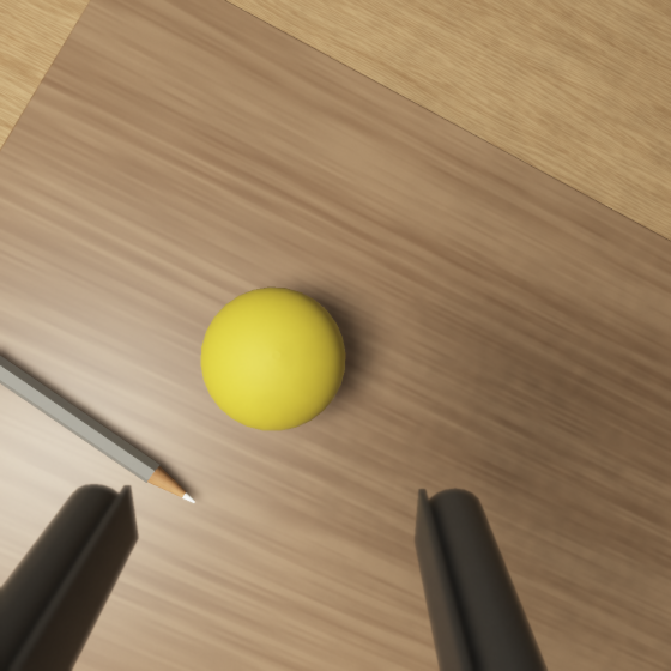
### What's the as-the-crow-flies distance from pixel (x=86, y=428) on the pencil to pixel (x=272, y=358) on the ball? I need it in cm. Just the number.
10.9

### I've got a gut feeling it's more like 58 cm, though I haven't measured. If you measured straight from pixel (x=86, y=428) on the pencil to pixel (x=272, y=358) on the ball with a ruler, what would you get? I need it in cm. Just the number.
10.9

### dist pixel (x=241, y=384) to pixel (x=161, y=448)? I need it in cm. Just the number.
8.2

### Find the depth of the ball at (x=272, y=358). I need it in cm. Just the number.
20.9

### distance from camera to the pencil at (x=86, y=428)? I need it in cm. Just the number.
25

